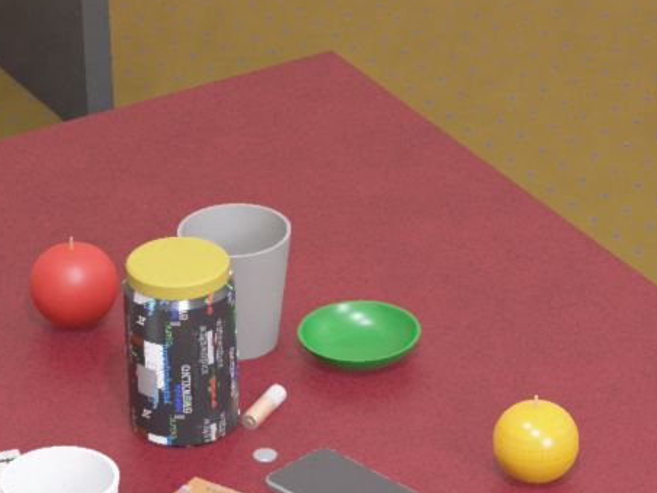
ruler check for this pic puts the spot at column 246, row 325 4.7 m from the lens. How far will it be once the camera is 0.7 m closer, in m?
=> 4 m
